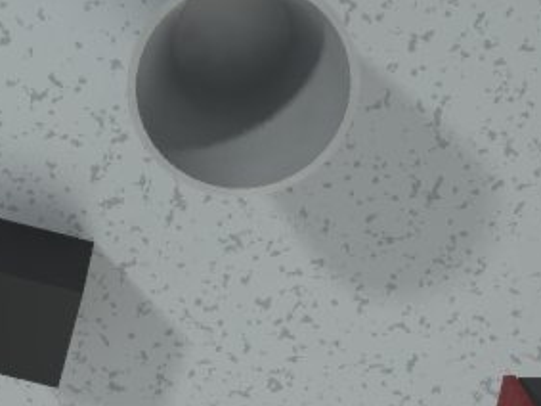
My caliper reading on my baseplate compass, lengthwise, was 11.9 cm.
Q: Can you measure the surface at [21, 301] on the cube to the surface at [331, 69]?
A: 15.1 cm
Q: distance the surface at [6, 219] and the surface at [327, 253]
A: 14.3 cm
